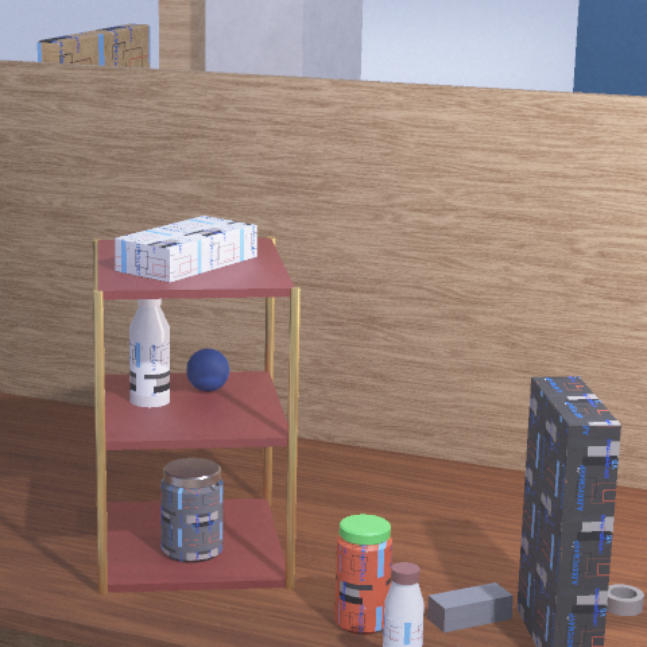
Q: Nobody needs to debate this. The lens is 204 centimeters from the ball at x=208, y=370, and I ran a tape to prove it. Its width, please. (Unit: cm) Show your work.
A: Depth = 204.0 cm (as stated)
Edge pixels: (192, 385), (223, 355)
Apparent size = √((223 - 192)² + (385 - 355)²) = 43 px
Focal length ≈ 1580 px
Actual size = depth × apparent size / focal length = 204.0 × 43 / 1580 = 5.6 cm
